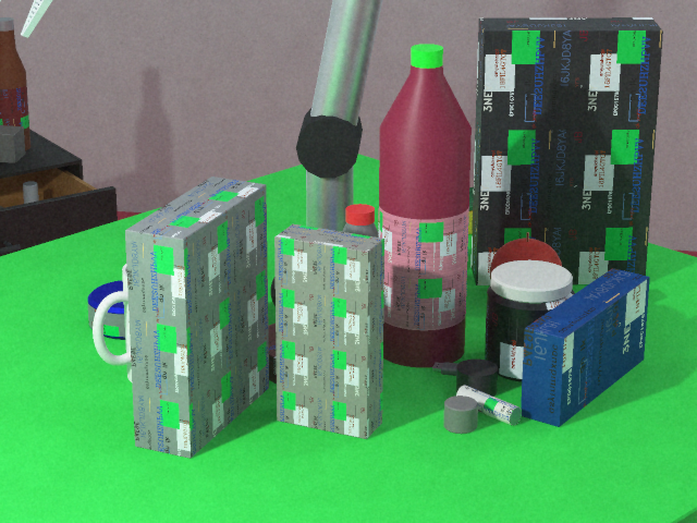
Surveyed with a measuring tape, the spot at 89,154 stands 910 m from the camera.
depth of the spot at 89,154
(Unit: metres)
That 910 m doesn't fit this picture. I'd estimate 4.53 m.
